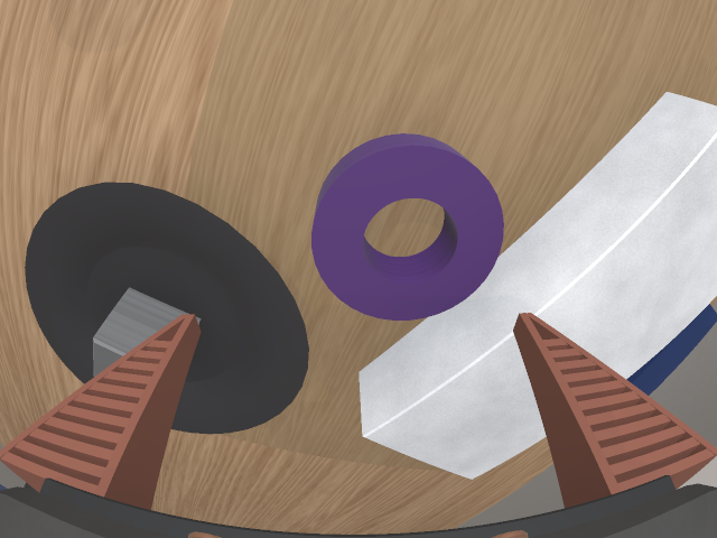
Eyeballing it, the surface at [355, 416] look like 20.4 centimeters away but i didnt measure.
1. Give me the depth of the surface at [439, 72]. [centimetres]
11 centimeters
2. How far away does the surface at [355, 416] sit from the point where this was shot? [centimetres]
20 centimeters
